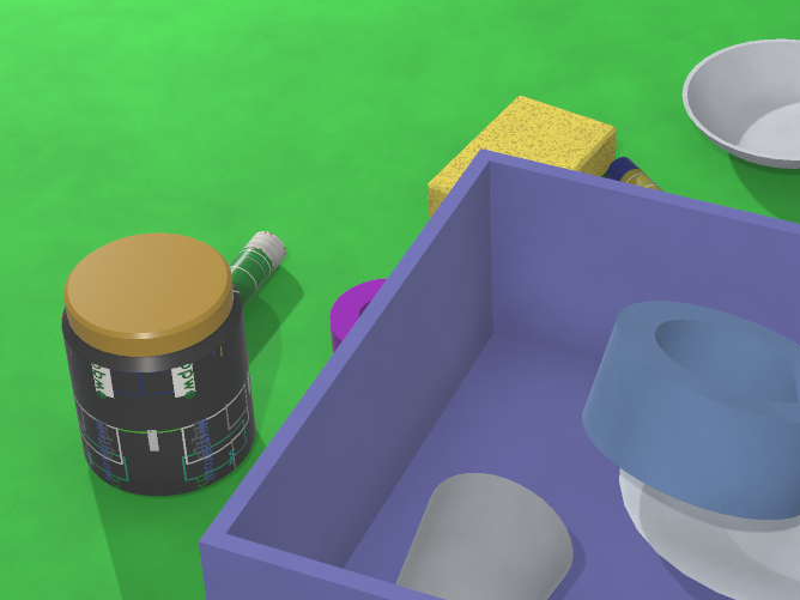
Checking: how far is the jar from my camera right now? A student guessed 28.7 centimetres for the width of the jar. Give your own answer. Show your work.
True size ≈ 8.6 cm
Opposite edges: (69, 374), (247, 354)
Size in the image = √((247 - 69)² + (374 - 354)²) = 179 px
Focal length ≈ 2240 px
Depth = focal length × true size / size in the image = 2240 × 8.6 / 179 = 107.6 cm
